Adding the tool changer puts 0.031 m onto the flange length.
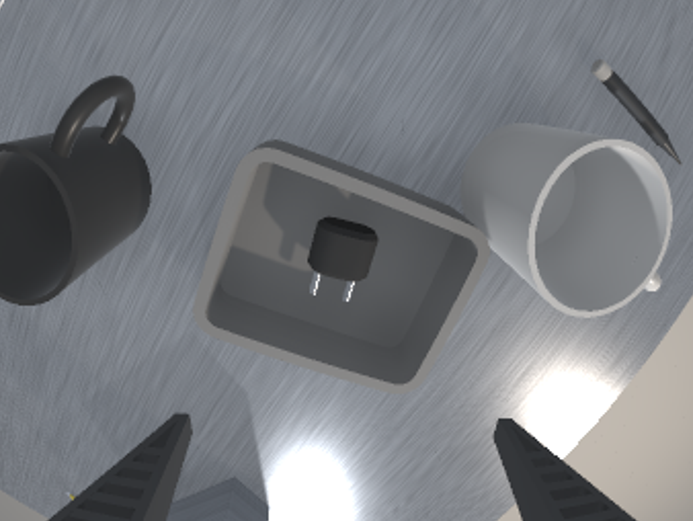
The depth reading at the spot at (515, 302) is 0.279 m.
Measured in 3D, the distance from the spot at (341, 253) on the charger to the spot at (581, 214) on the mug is 0.143 m.
